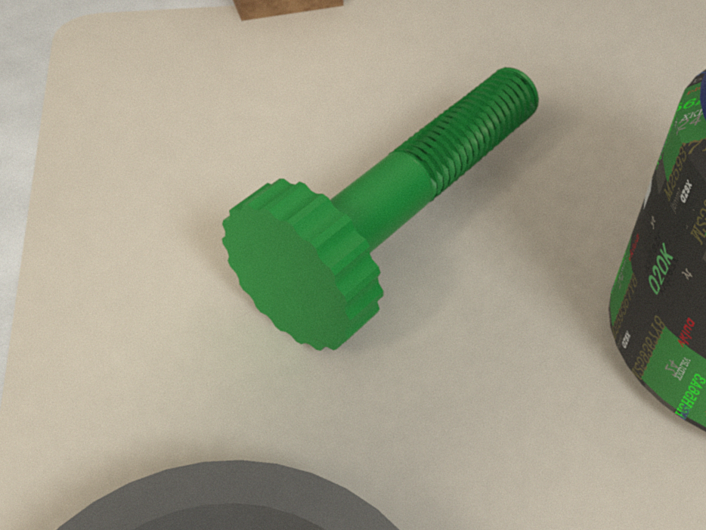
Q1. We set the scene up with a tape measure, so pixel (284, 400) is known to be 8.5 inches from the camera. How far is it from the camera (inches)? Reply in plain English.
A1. The distance from the camera to pixel (284, 400) is 8.5 inches.

